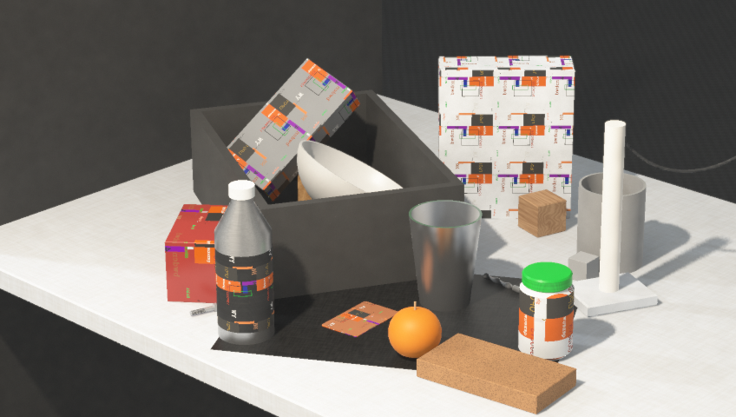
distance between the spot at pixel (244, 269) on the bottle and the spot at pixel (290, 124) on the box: 0.41 meters
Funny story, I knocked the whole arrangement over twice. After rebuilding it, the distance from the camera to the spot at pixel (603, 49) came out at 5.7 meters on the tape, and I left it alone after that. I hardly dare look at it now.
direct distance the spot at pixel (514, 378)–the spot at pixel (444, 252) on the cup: 0.23 meters
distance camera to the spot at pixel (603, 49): 5.7 meters
